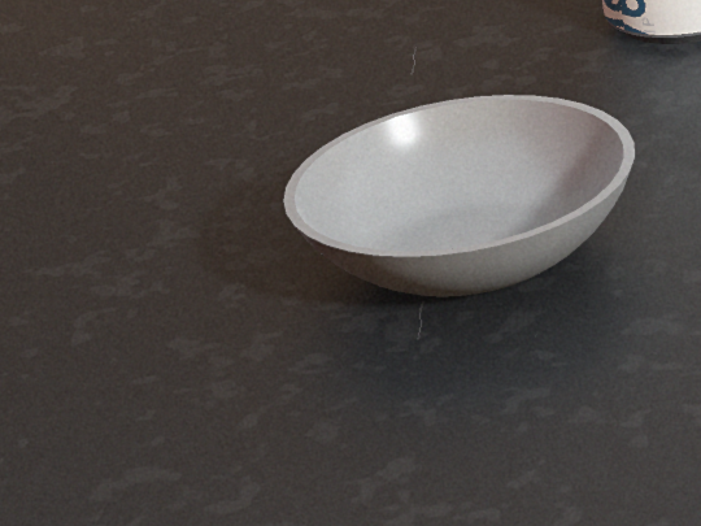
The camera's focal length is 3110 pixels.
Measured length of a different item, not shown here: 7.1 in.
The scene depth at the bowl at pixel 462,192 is 35 in.
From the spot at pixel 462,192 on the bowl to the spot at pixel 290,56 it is 6 in.
